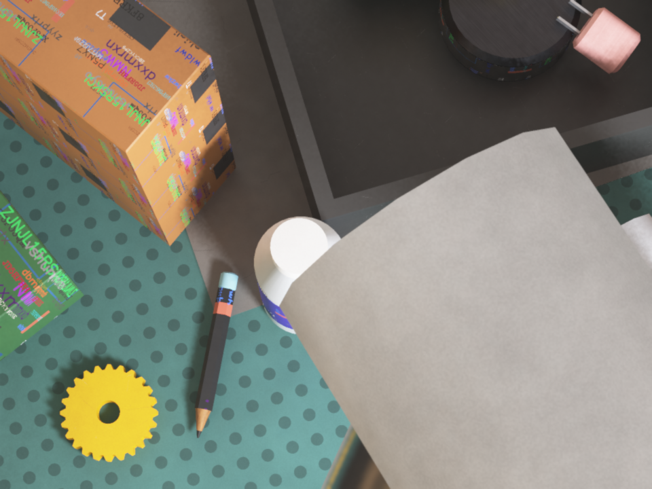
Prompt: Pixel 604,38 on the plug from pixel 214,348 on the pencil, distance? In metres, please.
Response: Straight line: 0.295 metres.

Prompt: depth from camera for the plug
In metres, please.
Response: Approximately 0.902 metres.

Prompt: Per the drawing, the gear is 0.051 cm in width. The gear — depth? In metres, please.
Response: It's 0.895 metres away.

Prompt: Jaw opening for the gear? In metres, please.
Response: Roughly 0.051 metres. The 0.051 cm figure must have the wrong number or unit.

